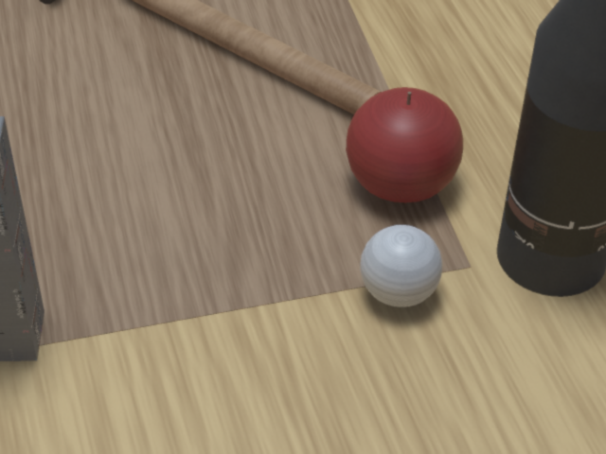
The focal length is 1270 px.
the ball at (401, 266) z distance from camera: 81.3 cm
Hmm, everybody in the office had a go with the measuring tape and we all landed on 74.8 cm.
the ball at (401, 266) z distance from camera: 74.8 cm
